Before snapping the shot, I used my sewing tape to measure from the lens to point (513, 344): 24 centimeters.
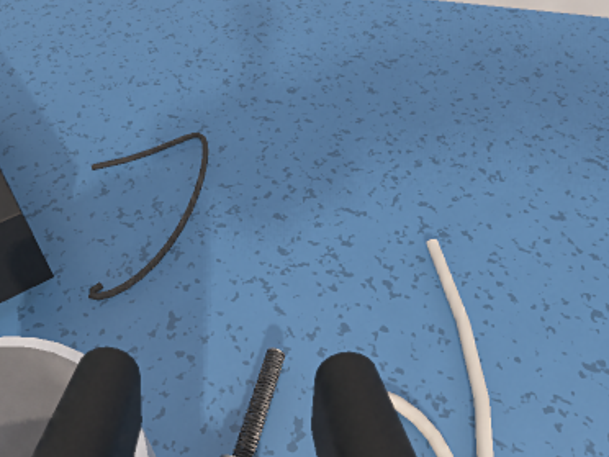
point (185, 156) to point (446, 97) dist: 18.2 centimeters.
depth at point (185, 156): 30.3 centimeters.
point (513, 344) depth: 24 centimeters.
